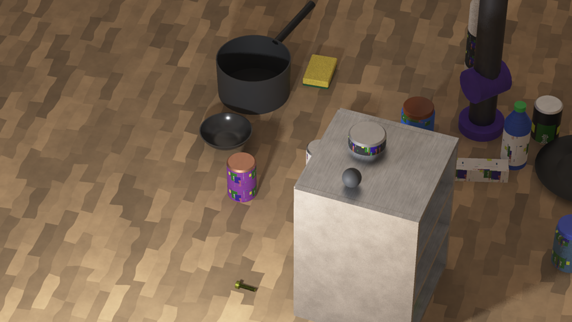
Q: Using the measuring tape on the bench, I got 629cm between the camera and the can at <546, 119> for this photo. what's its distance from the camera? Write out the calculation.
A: Distance = 629.0 cm (from the question)
So the depth is 629.0 cm.
